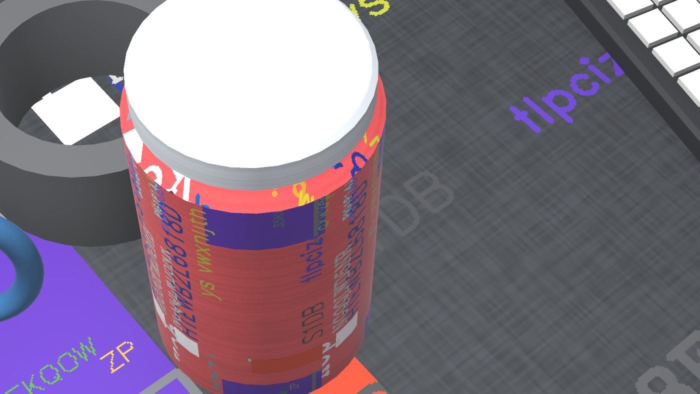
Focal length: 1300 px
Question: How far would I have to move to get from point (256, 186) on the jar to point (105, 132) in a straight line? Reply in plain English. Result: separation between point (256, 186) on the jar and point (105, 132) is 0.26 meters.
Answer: The 3D distance between point (256, 186) on the jar and point (105, 132) comes to 0.26 meters.

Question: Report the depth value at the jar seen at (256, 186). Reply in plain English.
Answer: Measured from the camera, the jar seen at (256, 186) is 0.478 meters away.

